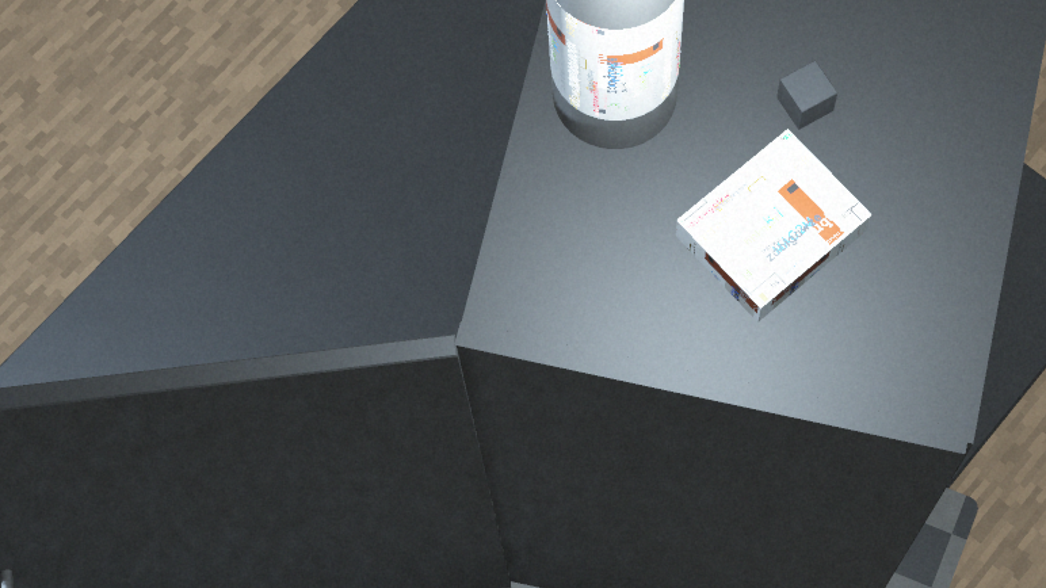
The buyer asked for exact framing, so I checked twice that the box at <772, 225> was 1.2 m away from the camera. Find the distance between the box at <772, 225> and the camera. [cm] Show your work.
Distance ≈ 120.0 cm (from the question)
No estimate is needed, so the answer is 120.0 cm.
